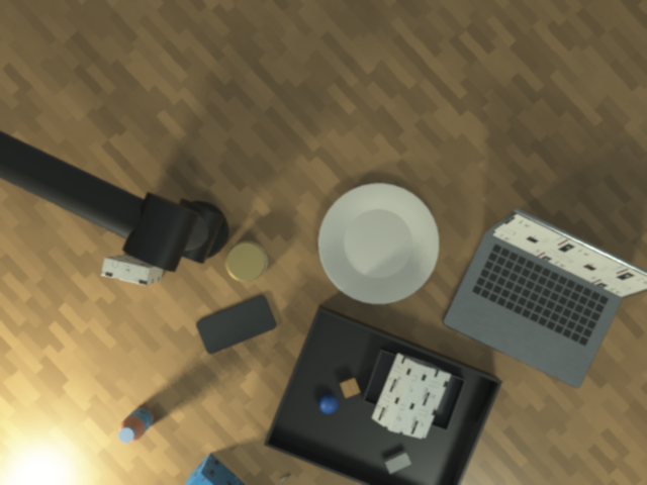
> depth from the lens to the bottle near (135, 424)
1.8m
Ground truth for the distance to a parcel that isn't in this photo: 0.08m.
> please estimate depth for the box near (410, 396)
1.82m
